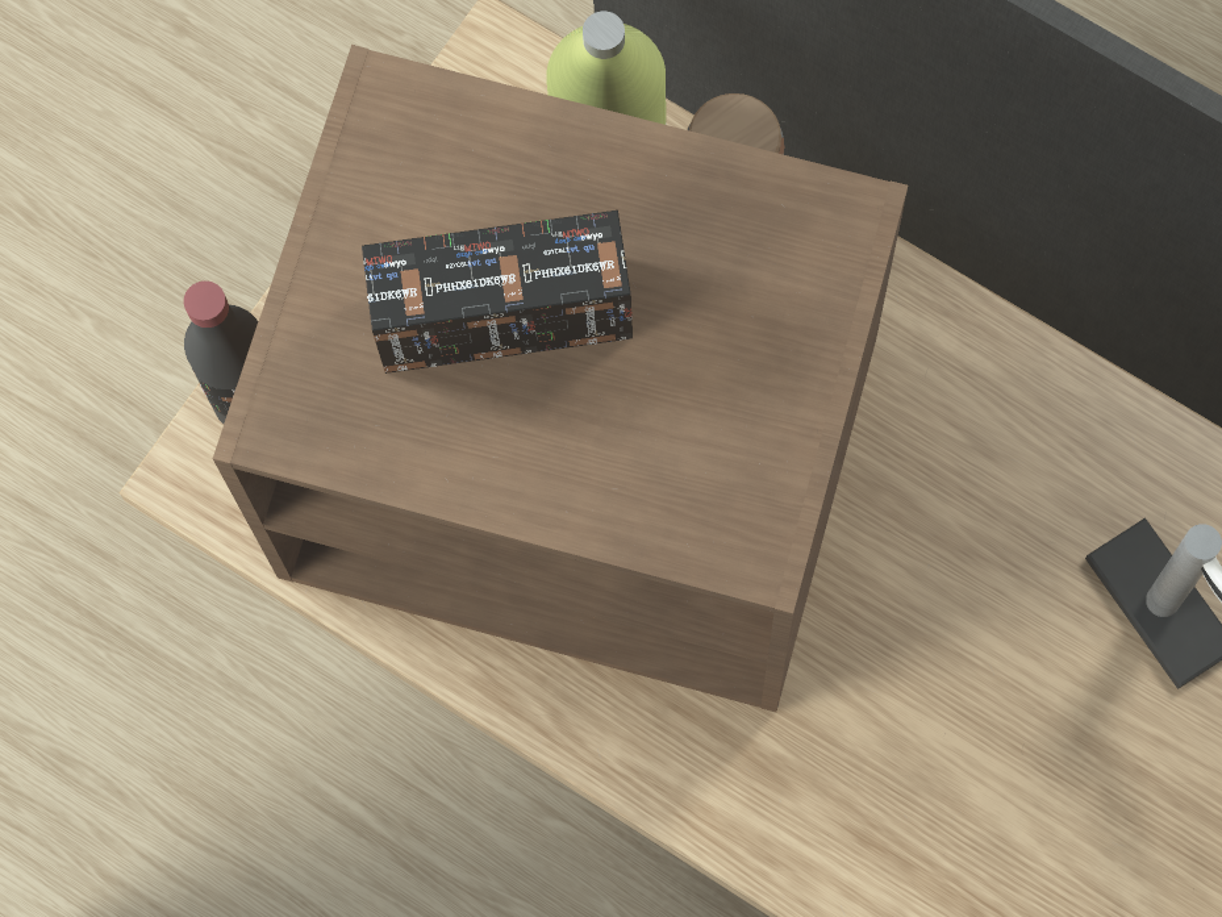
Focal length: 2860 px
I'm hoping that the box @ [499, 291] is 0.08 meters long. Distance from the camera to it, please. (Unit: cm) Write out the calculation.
Actual size ≈ 16.8 cm
Edges: (370, 309), (627, 274)
Size in pixels = √((627 − 370)² + (309 − 274)²) = 259 px
Distance = focal length × actual size / size in pixels = 2860 × 16.8 / 259 = 185.5 cm
